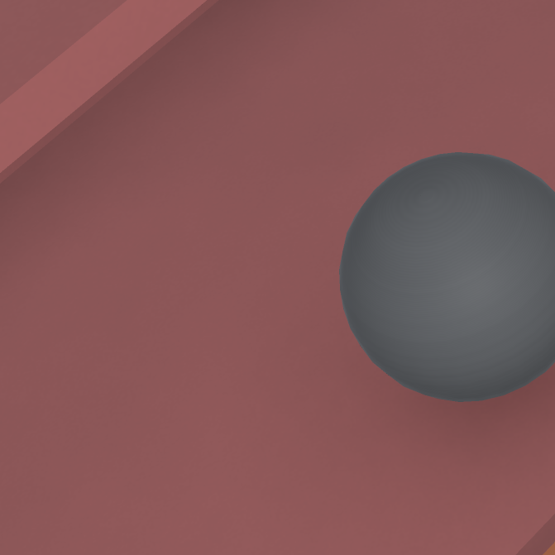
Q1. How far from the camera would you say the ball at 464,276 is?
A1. Depth: 255 mm.

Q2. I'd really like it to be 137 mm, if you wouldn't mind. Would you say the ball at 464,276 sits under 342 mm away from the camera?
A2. Yes

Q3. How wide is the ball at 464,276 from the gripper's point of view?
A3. It's about 43 mm across.

